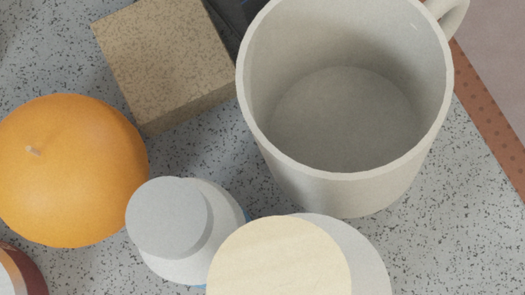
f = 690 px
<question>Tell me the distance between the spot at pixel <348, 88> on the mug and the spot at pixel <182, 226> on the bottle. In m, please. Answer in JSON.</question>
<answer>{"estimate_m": 0.166}</answer>
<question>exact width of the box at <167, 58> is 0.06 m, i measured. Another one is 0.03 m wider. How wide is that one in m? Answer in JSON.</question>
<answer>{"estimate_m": 0.09}</answer>
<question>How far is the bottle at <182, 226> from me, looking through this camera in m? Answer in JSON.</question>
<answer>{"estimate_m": 0.251}</answer>
